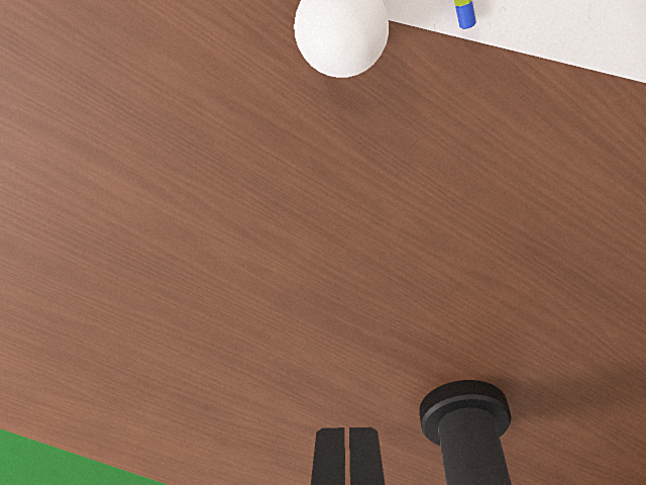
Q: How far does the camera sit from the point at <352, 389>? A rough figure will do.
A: 57 centimeters.
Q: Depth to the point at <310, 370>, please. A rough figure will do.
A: 55 centimeters.
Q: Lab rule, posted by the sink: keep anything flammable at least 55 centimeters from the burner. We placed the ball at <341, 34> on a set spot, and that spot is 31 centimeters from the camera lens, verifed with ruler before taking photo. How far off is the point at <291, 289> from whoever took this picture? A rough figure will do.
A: 50 centimeters.
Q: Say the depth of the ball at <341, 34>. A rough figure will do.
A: 31 centimeters.
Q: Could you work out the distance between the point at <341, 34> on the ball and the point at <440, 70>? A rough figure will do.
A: 9 centimeters.
